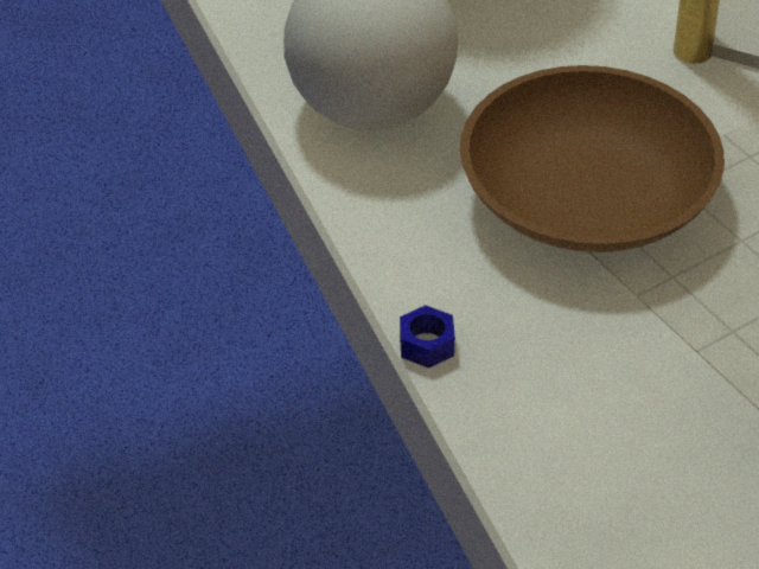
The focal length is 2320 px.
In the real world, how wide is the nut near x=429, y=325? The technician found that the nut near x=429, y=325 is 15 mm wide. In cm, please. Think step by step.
Actual size ≈ 1.5 cm, as given
So the width is 1.5 cm.
